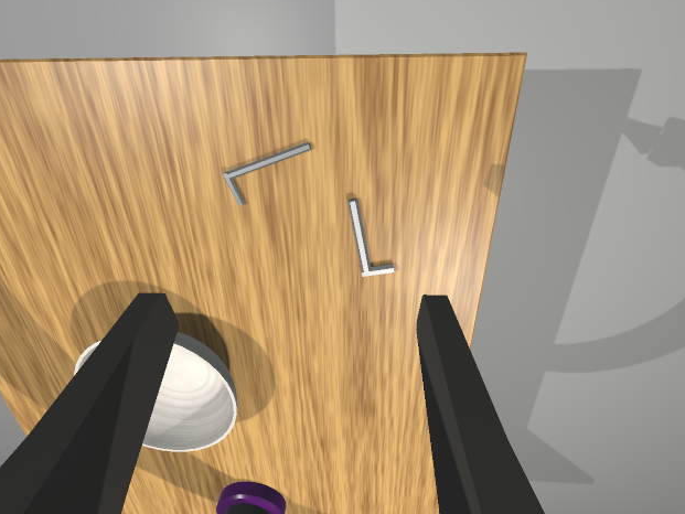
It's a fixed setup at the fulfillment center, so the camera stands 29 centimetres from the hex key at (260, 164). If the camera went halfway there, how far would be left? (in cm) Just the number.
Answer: 14.5
